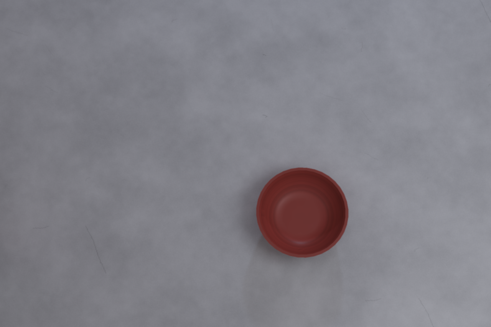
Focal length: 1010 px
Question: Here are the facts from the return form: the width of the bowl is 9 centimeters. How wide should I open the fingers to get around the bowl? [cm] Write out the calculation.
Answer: True span = 9.0 cm, as given
So the width is 9.0 cm.
